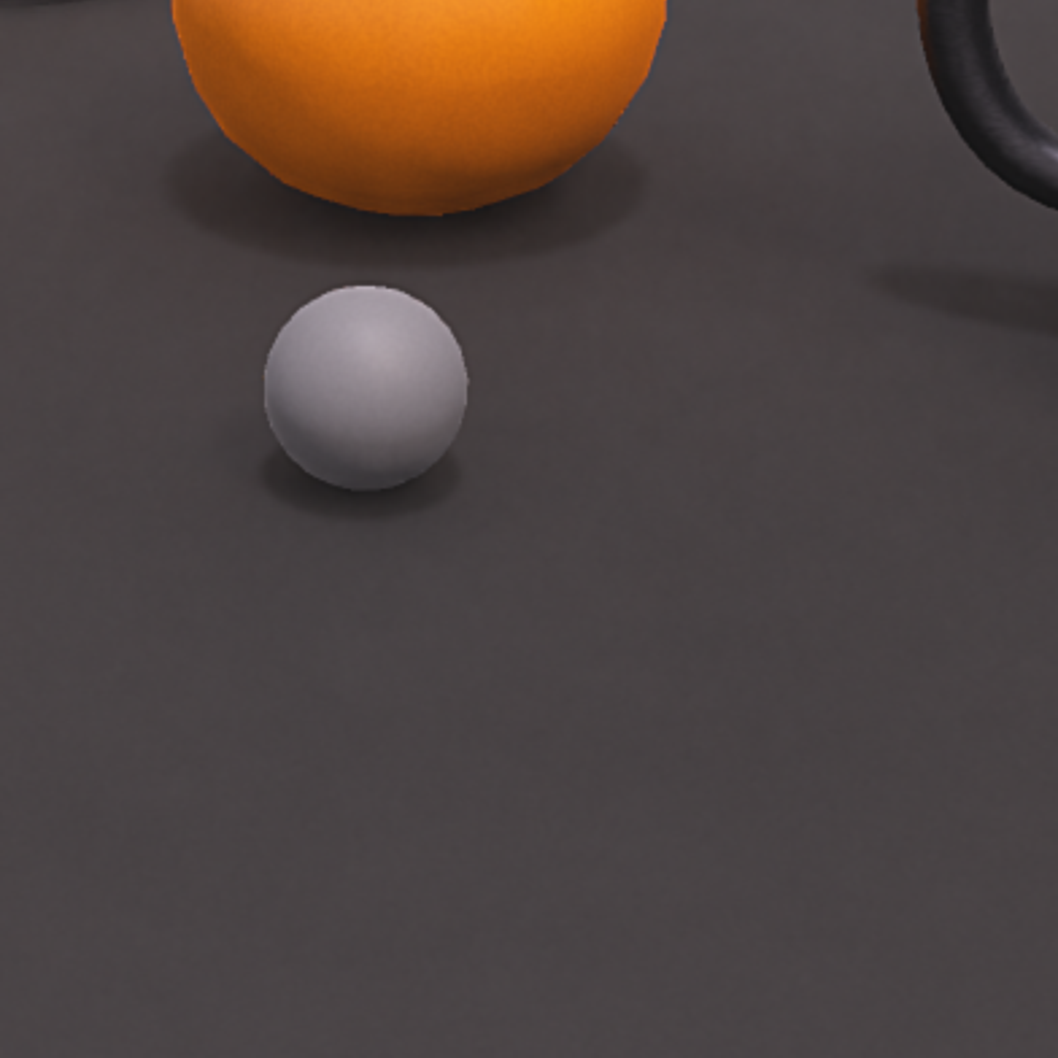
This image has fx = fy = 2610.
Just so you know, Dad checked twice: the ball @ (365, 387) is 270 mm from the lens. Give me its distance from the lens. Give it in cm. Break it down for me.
Depth ≈ 27.0 cm (from the question)
There's nothing to calculate: the depth is 27.0 cm.
